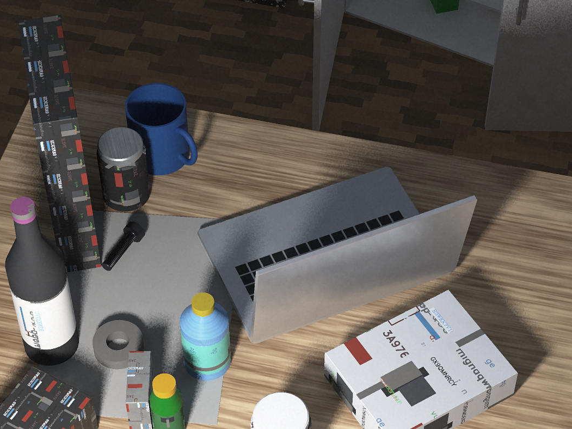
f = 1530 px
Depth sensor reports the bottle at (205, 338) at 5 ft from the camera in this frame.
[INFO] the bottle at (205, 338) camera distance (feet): 5
